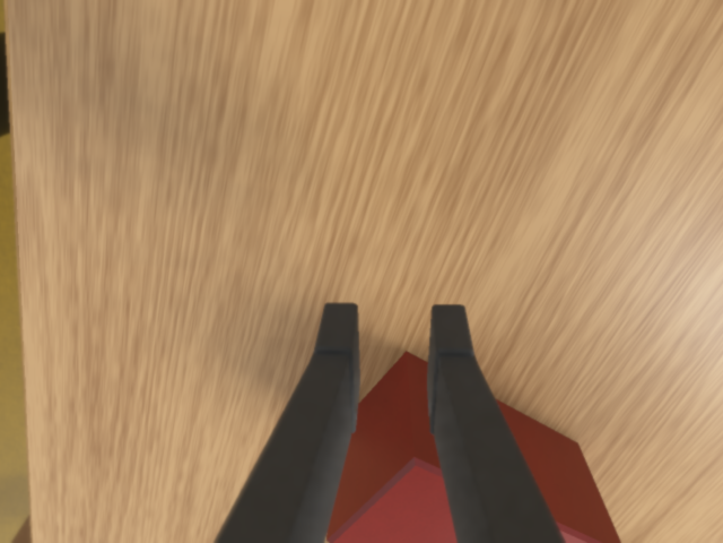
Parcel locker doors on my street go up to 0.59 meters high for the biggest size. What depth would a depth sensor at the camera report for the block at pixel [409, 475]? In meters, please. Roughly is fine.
0.13 meters.
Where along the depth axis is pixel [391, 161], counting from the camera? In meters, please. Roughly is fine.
0.13 meters.
